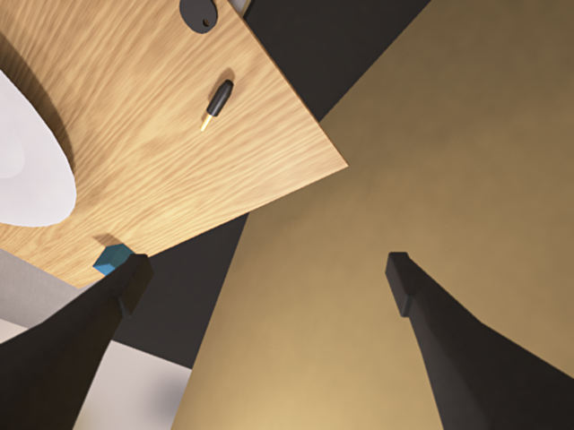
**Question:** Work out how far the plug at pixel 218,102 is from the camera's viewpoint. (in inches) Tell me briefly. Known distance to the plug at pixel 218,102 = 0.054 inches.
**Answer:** I think there's been a mix-up: it looks like 7.9 inches, not 0.054 inches.

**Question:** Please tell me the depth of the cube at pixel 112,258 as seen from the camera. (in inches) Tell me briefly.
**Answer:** The camera is 14 inches from the cube at pixel 112,258.

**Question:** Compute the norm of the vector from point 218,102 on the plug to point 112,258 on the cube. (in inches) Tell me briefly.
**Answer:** approx 10 inches

